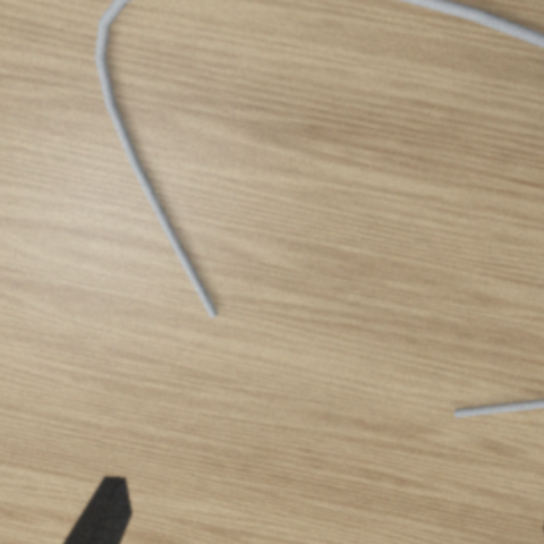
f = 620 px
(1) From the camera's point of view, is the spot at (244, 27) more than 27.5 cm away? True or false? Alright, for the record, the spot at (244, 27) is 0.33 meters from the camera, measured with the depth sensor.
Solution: true
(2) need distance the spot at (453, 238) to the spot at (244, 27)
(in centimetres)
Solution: 16.4 cm
